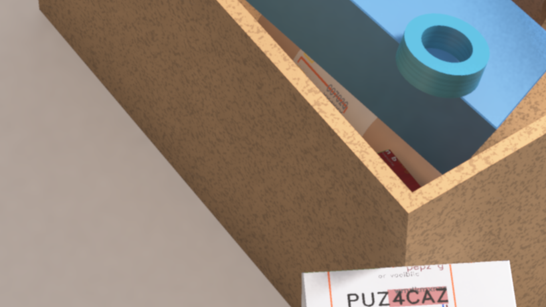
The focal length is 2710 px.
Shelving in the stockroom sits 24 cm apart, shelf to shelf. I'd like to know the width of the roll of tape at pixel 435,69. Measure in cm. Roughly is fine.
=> 5
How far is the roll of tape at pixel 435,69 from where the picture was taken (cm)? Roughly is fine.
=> 159
